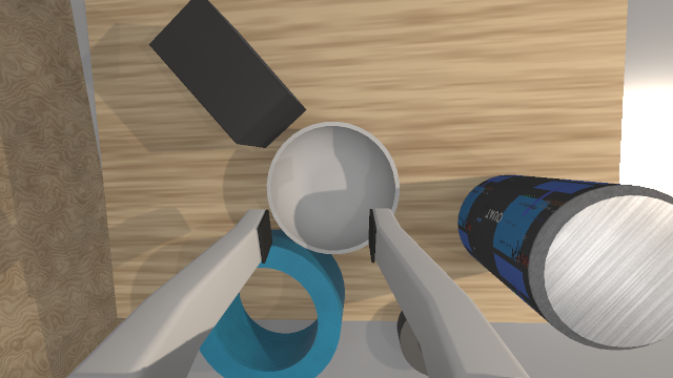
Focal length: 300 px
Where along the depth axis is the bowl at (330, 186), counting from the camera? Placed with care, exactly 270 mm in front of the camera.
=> That's given as 270 mm.
